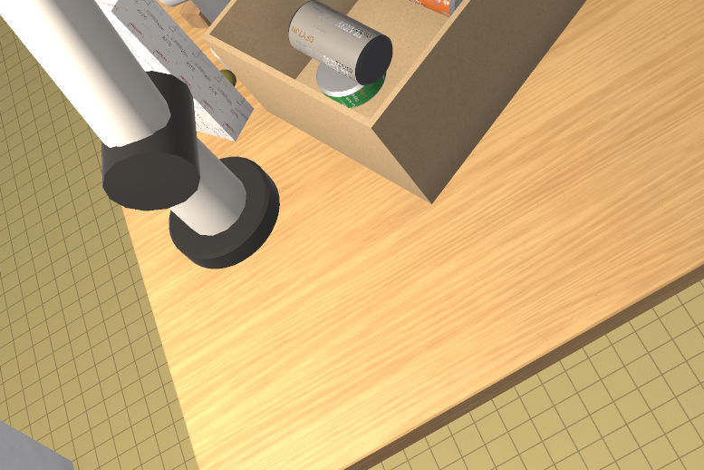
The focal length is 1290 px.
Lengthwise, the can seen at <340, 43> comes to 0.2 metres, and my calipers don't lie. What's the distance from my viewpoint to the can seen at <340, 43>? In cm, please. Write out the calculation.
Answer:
Real size ≈ 20.0 cm, as given
Endpoints: (291, 18), (388, 67)
Size in the image = √((388 - 291)² + (67 - 18)²) = 109 px
Distance from the camera = focal length · real size / size in the image = 1290 · 20.0 / 109 = 236.7 cm
